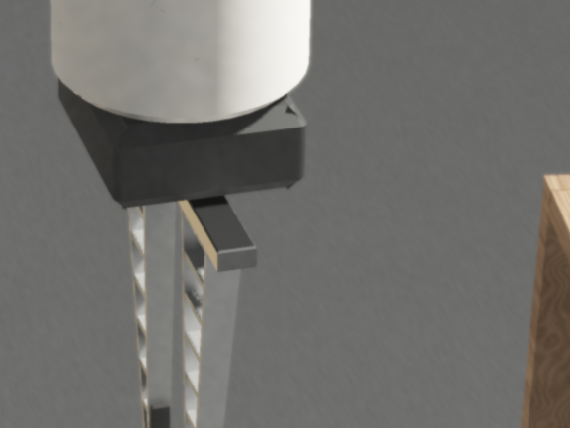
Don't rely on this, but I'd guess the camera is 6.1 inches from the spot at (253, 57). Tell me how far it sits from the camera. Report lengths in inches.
Along the camera's viewing axis, the spot at (253, 57) is 35 inches out.

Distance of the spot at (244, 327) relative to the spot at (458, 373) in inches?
The direct distance between the spot at (458, 373) and the spot at (244, 327) works out to 7.9 inches.

